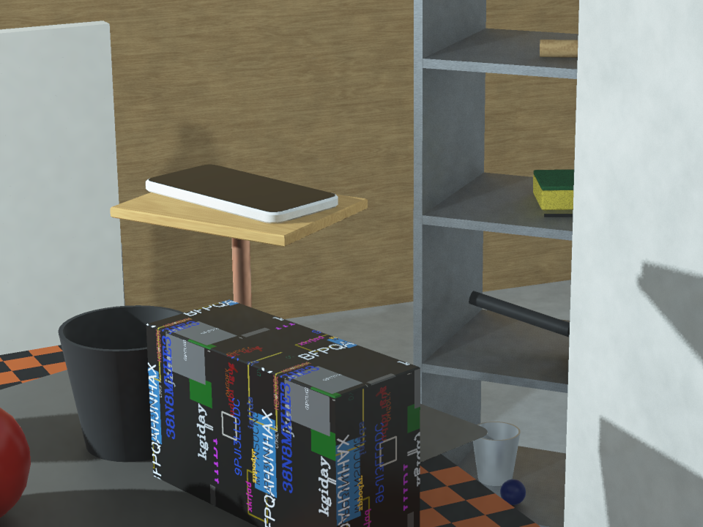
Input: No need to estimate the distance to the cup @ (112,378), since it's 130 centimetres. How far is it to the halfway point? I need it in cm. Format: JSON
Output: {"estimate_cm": 65}
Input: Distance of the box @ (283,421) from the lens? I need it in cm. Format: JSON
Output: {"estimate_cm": 117.3}
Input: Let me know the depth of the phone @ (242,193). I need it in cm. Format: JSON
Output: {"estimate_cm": 146.3}
